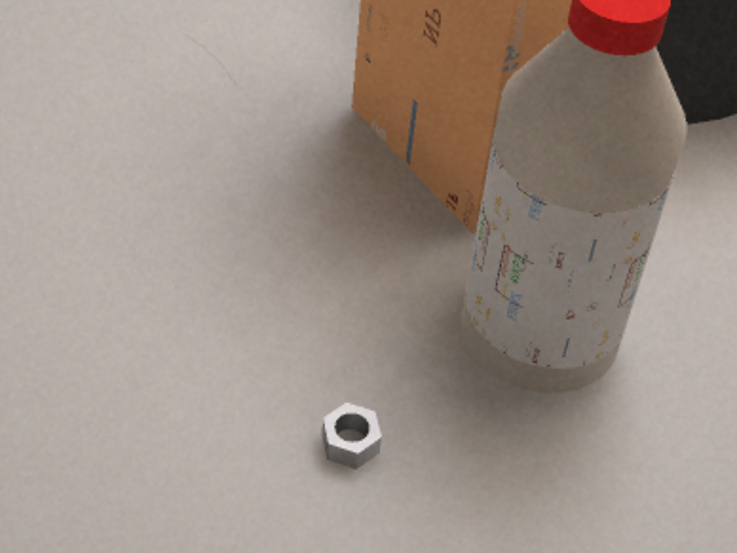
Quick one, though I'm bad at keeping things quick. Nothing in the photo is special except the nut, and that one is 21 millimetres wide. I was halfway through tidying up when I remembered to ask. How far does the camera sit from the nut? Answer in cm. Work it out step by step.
True size = 2.1 cm (your figure)
Endpoints: (323, 442), (379, 429)
Size in the image = √((379 - 323)² + (442 - 429)²) = 57 px
Focal length ≈ 1340 px
Distance = focal length · true size / size in the image = 1340 · 2.1 / 57 = 49.4 cm
